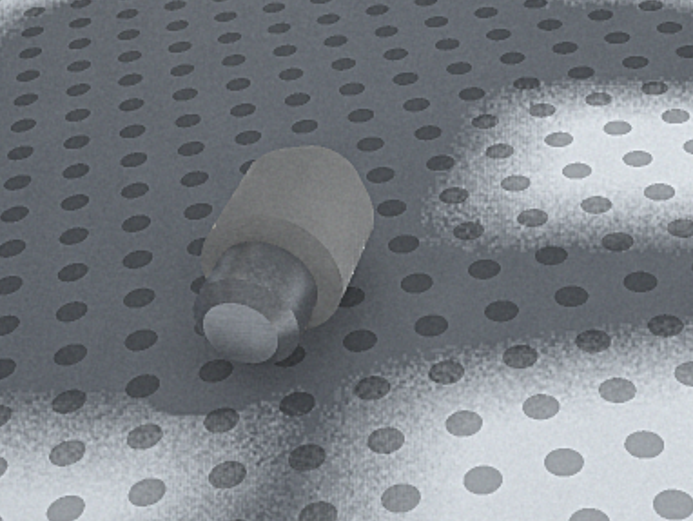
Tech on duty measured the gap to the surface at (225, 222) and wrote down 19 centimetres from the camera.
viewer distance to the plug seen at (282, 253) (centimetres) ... 19
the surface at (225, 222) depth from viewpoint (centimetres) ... 19
